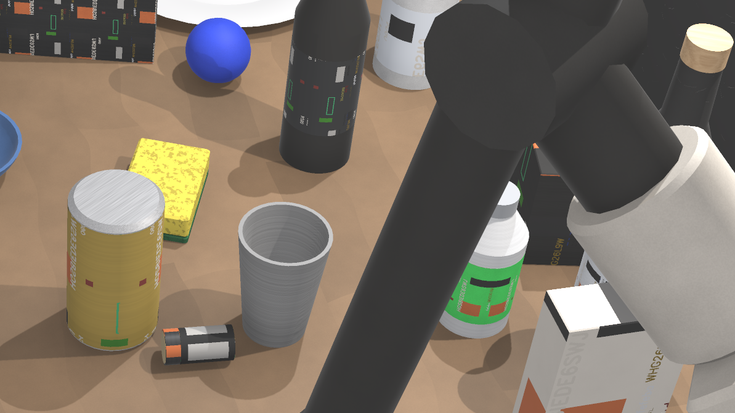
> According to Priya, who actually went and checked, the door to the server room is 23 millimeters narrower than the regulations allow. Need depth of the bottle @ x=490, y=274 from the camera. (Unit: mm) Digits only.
1182
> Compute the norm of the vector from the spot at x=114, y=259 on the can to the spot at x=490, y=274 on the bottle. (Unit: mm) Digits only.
273
